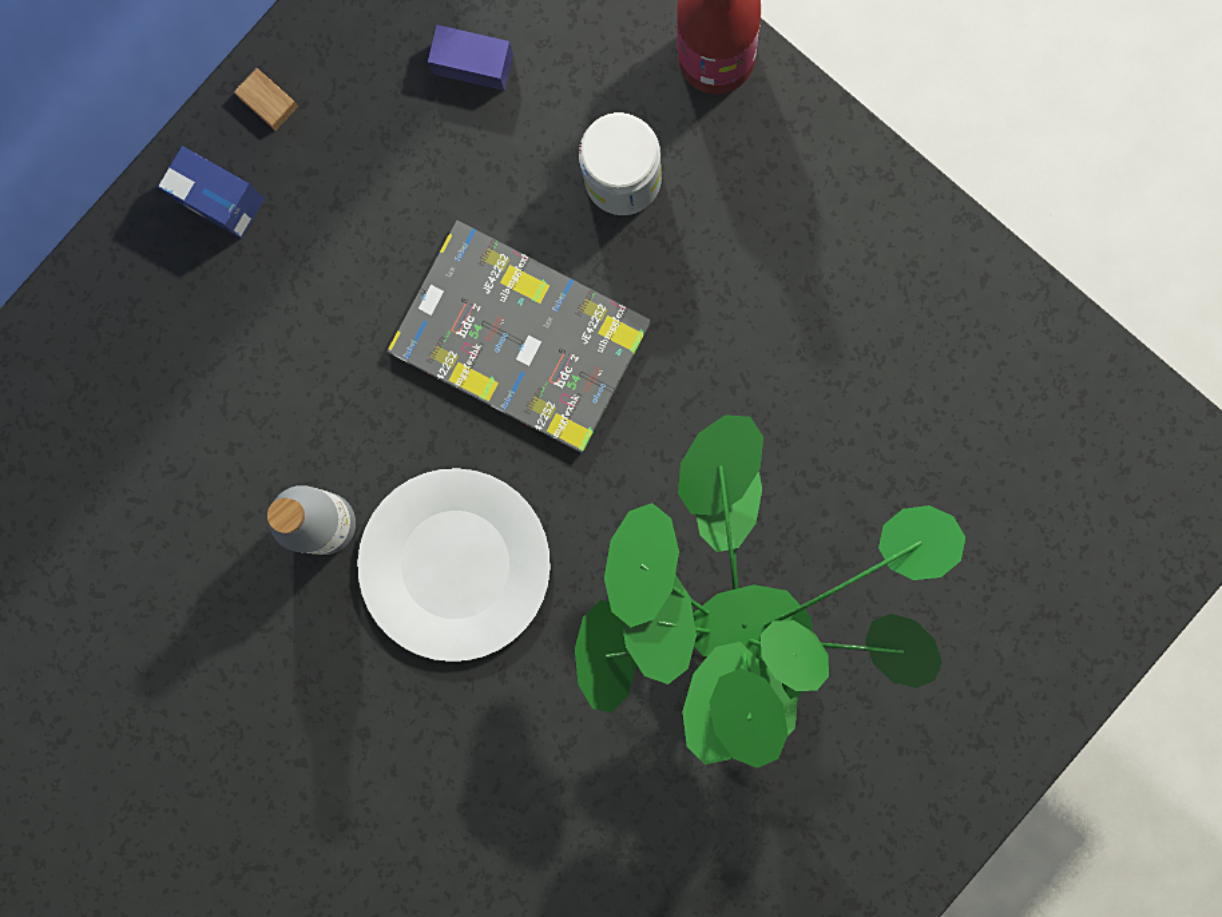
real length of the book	0.7 ft
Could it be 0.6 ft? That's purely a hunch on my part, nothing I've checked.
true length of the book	0.7 ft
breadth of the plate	0.6 ft
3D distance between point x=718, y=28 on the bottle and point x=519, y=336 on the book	1.2 ft
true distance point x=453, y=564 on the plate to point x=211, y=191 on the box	1.4 ft
